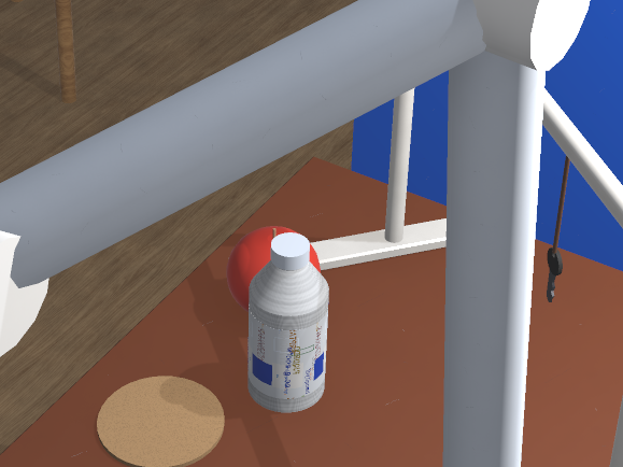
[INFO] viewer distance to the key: 111.3 centimeters
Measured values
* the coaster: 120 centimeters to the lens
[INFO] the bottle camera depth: 117.5 centimeters
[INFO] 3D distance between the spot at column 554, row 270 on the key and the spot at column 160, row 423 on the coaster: 33.8 centimeters
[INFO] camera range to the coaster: 120 centimeters
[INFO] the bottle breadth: 5.8 centimeters
